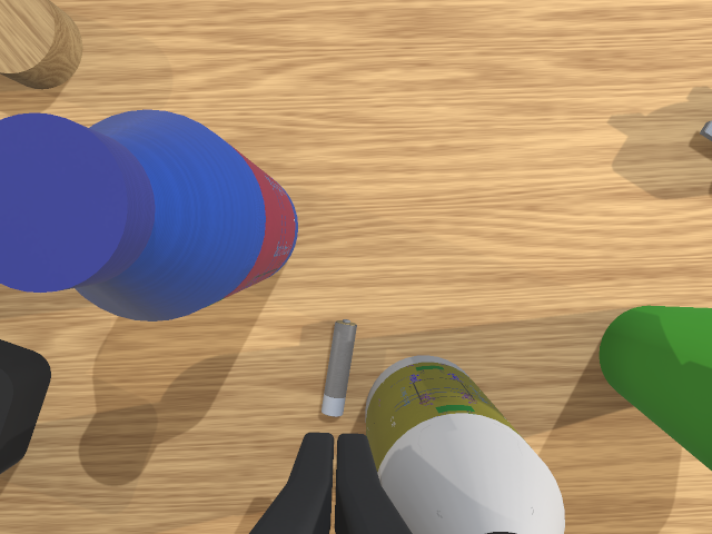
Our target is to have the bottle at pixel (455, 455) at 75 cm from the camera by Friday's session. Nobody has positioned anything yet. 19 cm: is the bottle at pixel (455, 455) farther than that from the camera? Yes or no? No
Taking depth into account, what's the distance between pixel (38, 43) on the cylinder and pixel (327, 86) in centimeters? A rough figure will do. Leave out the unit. 12
